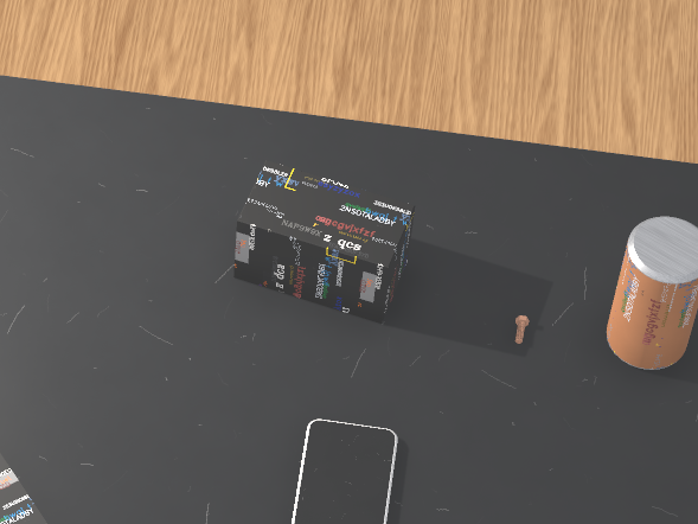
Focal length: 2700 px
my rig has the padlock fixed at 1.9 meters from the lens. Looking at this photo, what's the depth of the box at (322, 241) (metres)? Seen from the camera, the box at (322, 241) lies at a depth of 2.13 meters.
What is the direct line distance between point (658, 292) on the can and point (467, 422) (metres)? Point (658, 292) on the can and point (467, 422) are 0.18 meters apart.
